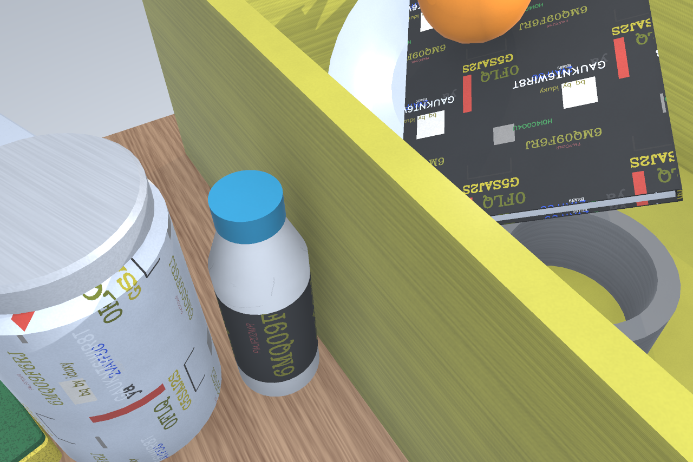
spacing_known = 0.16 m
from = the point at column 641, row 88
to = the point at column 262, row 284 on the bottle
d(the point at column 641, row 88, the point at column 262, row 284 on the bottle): 0.16 m
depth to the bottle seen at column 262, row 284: 0.21 m
